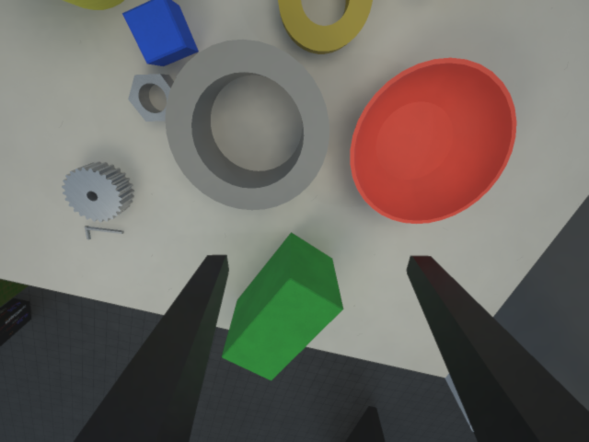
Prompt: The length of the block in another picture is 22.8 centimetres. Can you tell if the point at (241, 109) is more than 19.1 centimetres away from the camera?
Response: Yes

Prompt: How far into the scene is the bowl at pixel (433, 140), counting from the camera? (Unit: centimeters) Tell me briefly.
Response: 23.9 centimetres.

